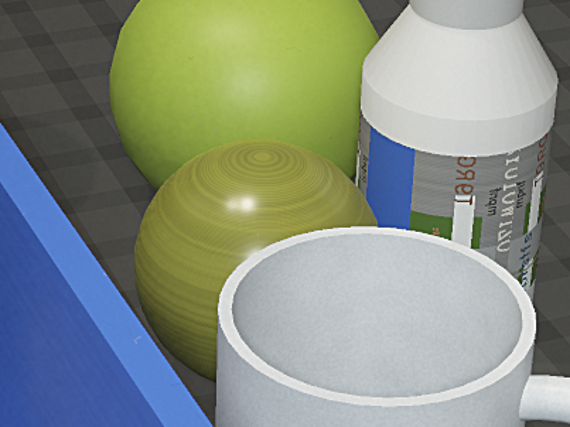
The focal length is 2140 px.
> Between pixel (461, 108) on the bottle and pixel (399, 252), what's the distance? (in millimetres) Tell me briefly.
Roughly 64mm.
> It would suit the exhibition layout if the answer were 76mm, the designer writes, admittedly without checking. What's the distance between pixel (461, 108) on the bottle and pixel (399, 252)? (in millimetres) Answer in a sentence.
I'd say 64mm.
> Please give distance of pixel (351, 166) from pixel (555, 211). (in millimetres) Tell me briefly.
74mm or so.
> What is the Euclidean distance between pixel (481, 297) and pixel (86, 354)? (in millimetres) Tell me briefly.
approx 128mm
